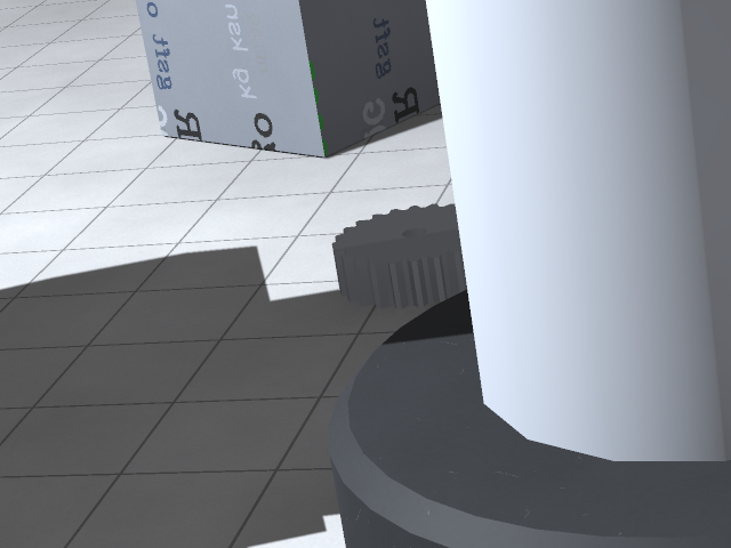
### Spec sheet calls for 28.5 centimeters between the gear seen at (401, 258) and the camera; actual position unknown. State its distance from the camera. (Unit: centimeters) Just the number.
46.9

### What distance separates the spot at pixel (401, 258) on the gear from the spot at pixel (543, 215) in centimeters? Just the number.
17.3

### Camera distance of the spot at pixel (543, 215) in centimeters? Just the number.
29.7

